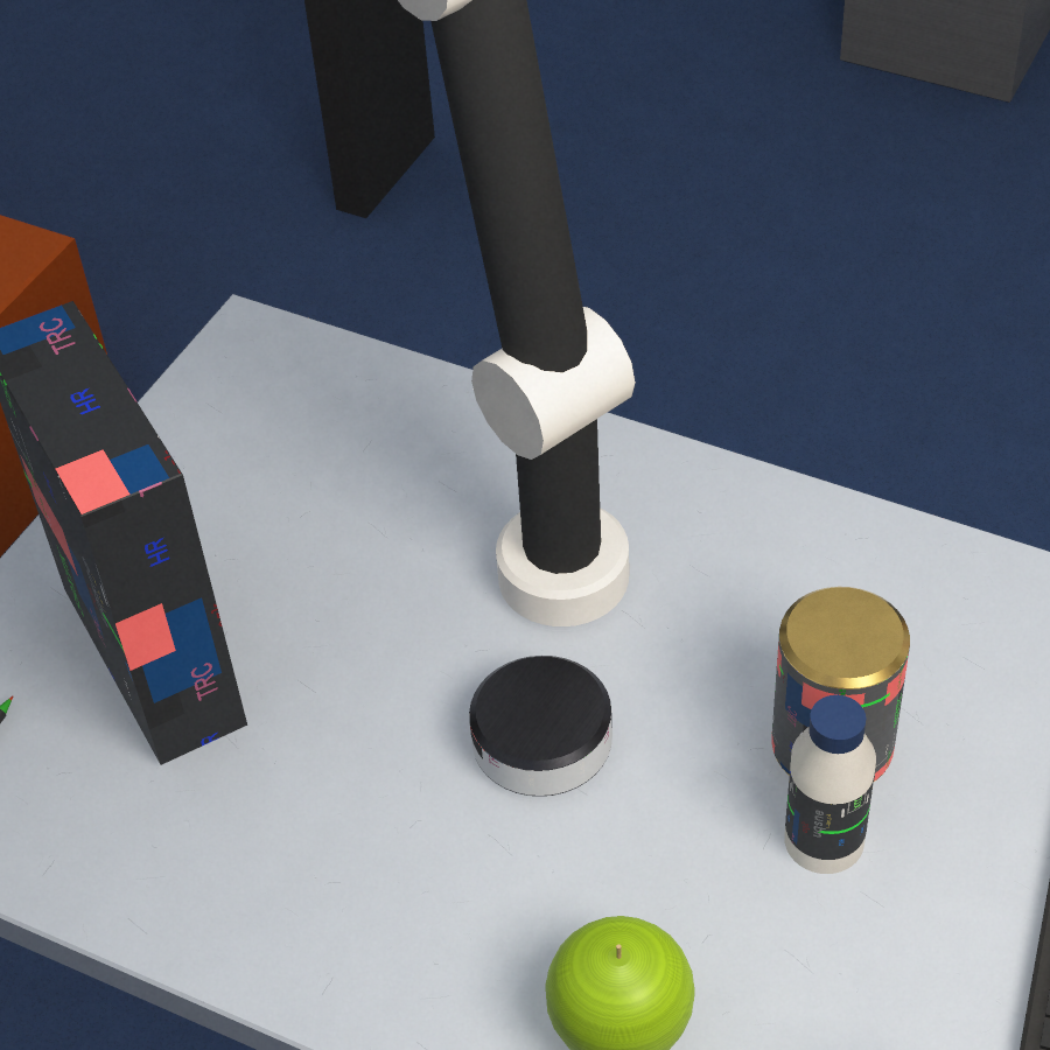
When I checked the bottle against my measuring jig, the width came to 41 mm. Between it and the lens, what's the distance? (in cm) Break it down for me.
Real size ≈ 4.1 cm (from the question)
Opposite edges: (788, 780), (872, 788)
Size in the image = sqrt((872 - 788)^2 + (788 - 780)^2) = 84 px
Focal length ≈ 1990 px
Depth = focal length * real size / size in the image = 1990 * 4.1 / 84 = 97.1 cm
